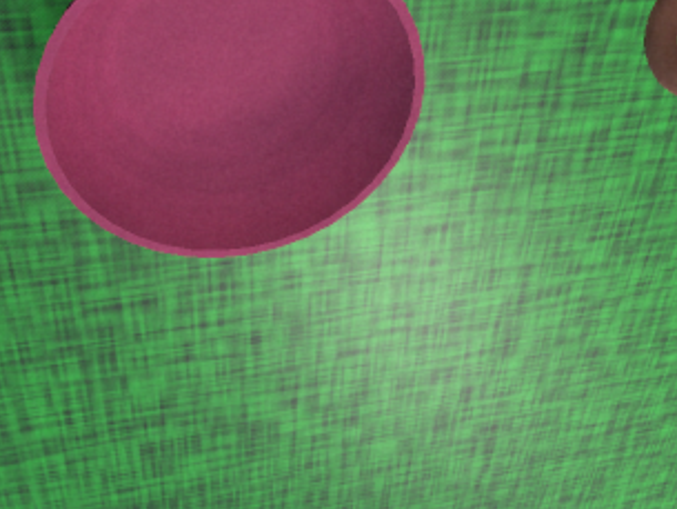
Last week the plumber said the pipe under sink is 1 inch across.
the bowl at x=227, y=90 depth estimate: 13 inches
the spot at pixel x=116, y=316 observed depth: 15 inches
